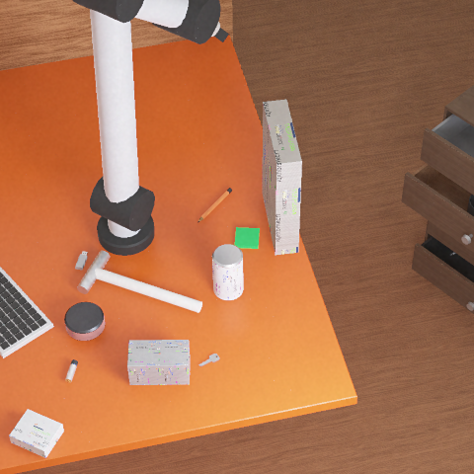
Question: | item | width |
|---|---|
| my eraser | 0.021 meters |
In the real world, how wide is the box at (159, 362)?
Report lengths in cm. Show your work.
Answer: Distance ≈ 256.7 cm
Opposite edges: (127, 362), (189, 362)
Span in the image = 189 − 127 = 62 px
Focal length ≈ 1250 px
Actual span = distance × span in the image / focal length = 256.7 × 62 / 1250 = 12.7 cm
